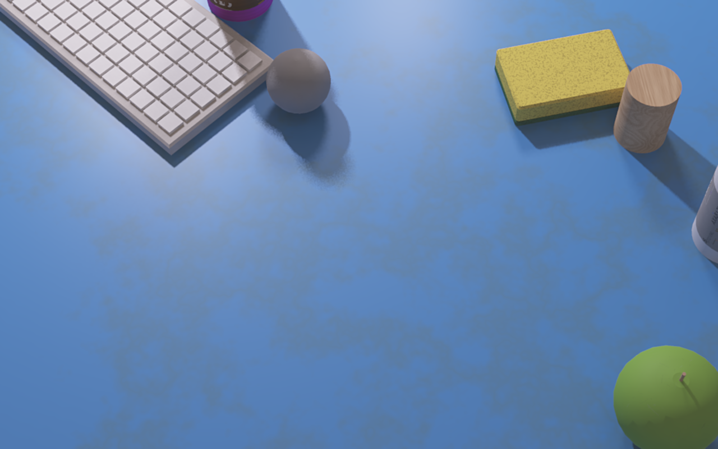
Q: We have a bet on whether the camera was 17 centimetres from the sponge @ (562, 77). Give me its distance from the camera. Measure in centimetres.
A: 99.5 centimetres
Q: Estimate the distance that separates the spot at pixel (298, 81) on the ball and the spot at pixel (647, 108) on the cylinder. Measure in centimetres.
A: 29.1 centimetres
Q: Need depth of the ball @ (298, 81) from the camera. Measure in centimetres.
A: 96.9 centimetres
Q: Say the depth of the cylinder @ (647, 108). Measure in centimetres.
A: 93.1 centimetres
